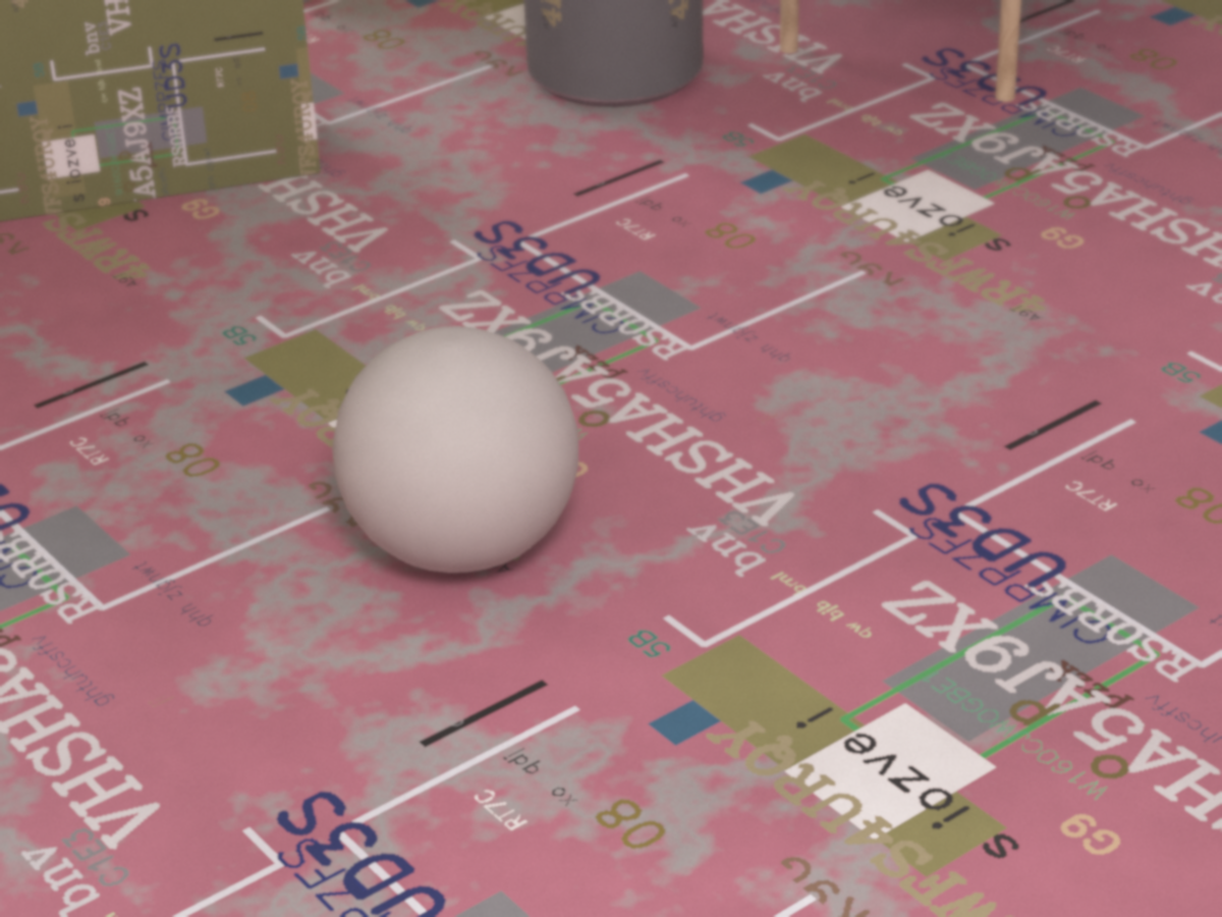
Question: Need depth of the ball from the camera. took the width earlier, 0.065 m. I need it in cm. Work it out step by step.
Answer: Actual size = 6.5 cm (from the question)
Edge pixels: (332, 449), (577, 449)
Apparent size = 577 - 332 = 245 px
Focal length ≈ 2600 px
Depth = focal length · actual size / apparent size = 2600 · 6.5 / 245 = 69.0 cm
